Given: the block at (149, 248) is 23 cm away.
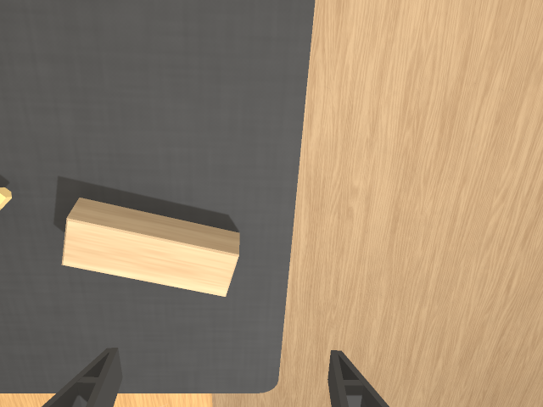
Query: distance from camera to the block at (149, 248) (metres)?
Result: 0.23 metres
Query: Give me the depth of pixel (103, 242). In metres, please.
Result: ~0.227 metres
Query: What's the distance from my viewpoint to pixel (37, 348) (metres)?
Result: ~0.288 metres
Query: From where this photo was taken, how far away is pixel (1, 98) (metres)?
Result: ~0.212 metres
